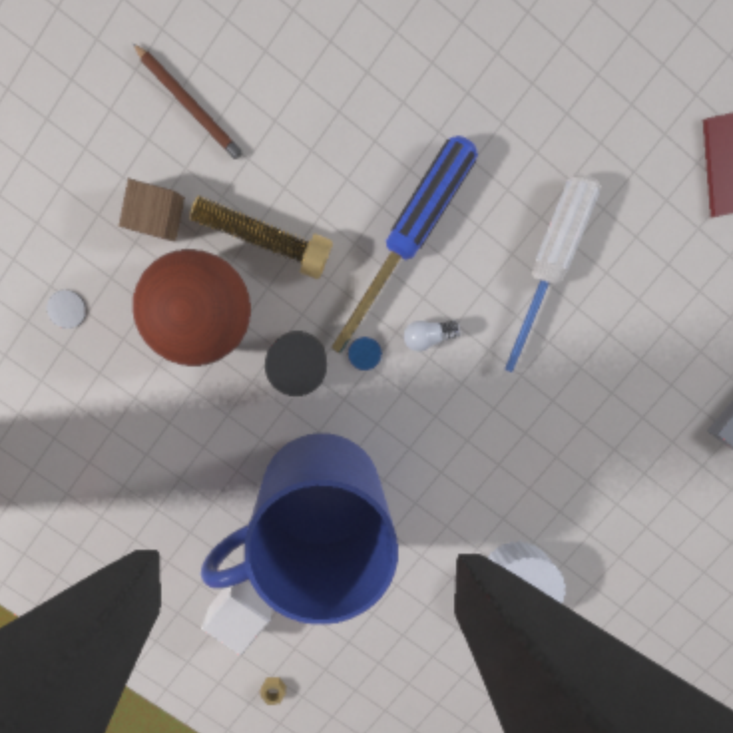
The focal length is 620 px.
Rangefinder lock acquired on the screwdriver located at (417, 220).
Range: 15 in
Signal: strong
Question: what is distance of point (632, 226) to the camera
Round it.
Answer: The camera is 16 in from point (632, 226).

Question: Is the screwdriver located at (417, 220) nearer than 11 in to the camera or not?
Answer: no

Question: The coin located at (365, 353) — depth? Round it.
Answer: 16 in.

